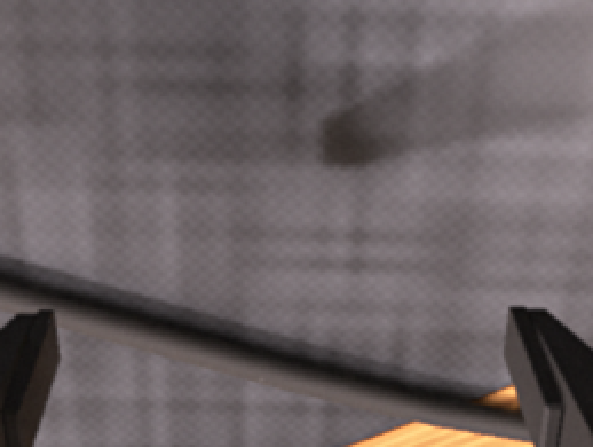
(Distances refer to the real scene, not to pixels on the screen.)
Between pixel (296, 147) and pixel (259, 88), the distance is 12 mm.
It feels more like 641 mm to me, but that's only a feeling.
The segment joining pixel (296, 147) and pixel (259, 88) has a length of 12 mm.
